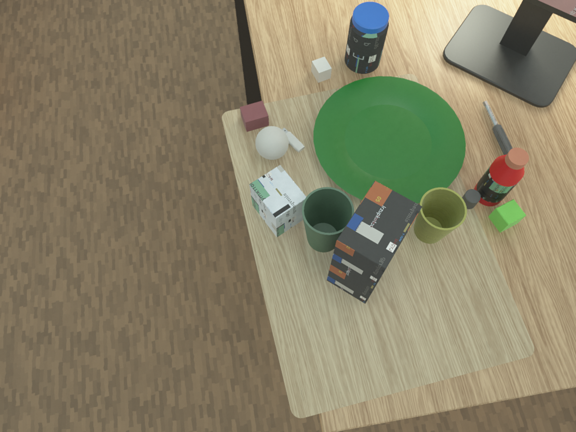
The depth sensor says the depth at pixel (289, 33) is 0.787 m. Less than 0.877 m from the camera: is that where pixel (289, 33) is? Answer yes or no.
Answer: Yes
